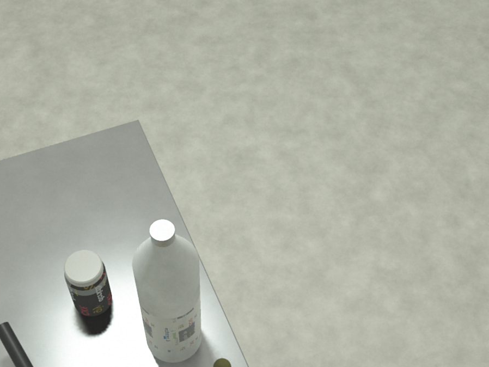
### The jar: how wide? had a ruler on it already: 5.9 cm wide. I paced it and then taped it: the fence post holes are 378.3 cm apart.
5.9 cm wide.

